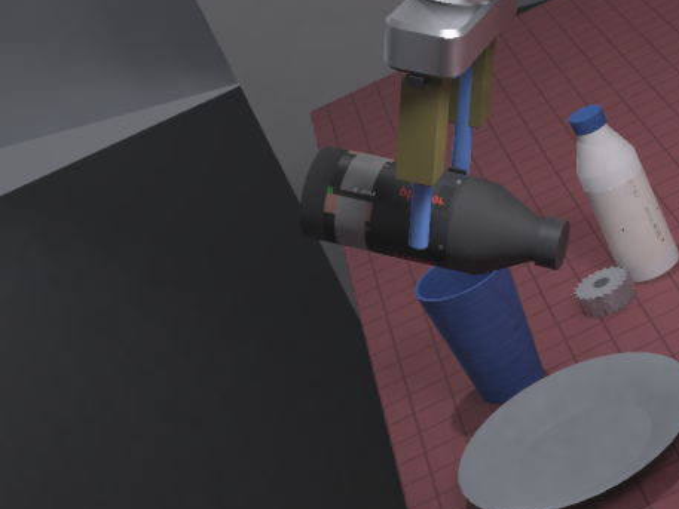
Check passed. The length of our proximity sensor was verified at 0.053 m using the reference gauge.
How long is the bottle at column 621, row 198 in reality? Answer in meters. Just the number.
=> 0.16
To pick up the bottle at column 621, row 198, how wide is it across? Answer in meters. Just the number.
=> 0.05
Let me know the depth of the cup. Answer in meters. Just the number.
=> 1.39
